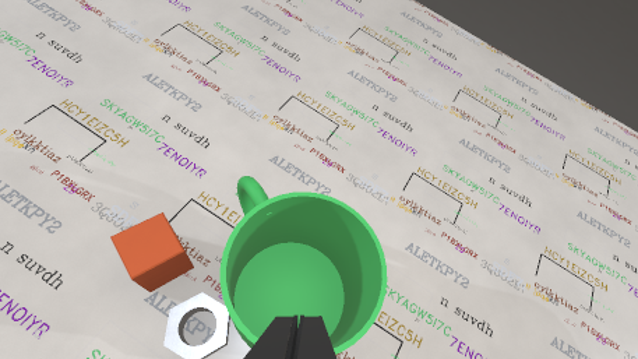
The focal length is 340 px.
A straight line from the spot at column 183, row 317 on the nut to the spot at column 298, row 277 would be 0.086 m long.
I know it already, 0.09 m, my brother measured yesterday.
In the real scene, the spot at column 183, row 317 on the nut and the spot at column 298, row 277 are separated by 0.09 m, point to point.
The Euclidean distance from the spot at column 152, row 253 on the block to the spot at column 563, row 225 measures 0.407 m.
